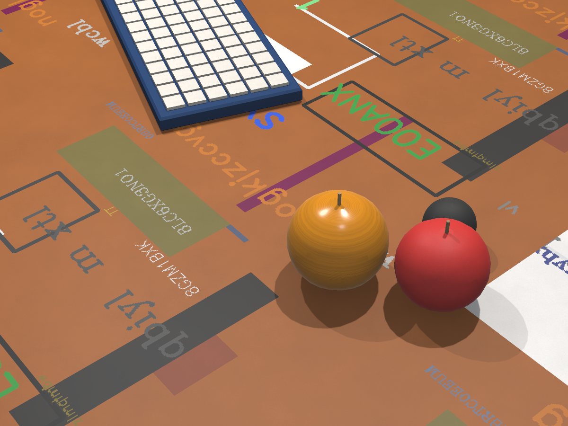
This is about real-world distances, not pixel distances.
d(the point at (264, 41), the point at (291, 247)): 310 millimetres
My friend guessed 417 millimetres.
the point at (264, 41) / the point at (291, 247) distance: 310 millimetres
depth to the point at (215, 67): 884 millimetres
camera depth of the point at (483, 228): 746 millimetres
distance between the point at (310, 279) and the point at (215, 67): 285 millimetres
